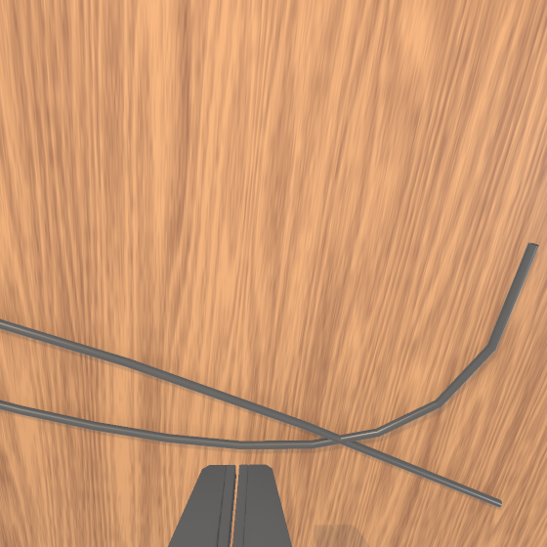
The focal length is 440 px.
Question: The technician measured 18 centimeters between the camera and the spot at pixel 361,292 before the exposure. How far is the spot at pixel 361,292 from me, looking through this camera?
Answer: 18 centimeters

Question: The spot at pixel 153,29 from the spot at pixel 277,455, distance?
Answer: around 18.6 centimeters

